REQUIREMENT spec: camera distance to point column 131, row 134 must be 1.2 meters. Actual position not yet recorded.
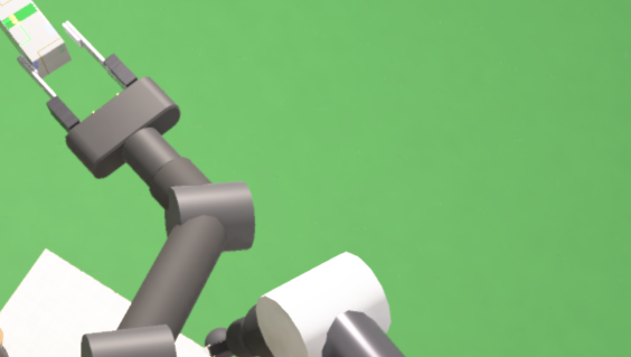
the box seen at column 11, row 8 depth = 1.9 meters
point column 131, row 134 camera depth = 1.8 meters
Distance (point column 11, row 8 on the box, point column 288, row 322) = 0.5 meters
